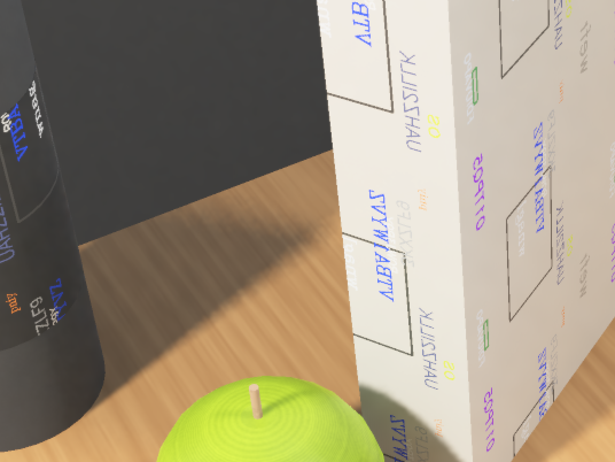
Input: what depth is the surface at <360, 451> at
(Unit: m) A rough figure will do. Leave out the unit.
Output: 0.46
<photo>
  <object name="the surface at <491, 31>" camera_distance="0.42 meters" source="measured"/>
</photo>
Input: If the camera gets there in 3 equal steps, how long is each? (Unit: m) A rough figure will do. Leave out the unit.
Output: 0.14
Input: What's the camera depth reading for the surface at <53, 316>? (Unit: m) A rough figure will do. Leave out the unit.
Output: 0.52
